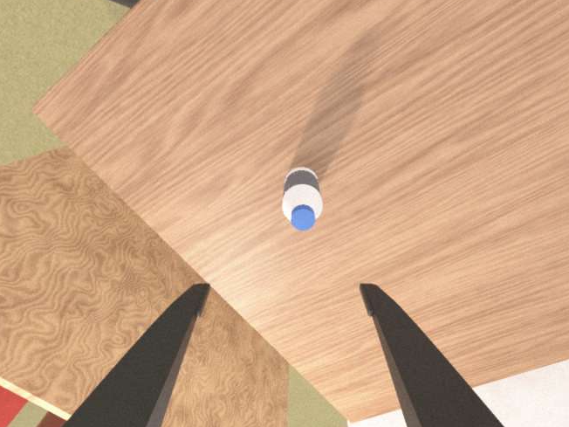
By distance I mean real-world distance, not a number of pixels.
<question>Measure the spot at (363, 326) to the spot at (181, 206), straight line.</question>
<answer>45.4 centimeters</answer>
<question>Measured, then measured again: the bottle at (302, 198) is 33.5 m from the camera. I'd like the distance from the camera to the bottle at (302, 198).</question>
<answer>It looks closer to 33.5 centimeters, so I'd double-check that 33.5 m.</answer>
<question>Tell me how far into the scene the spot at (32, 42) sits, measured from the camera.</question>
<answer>115.4 centimeters</answer>
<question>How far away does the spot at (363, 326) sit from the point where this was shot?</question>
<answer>58.4 centimeters</answer>
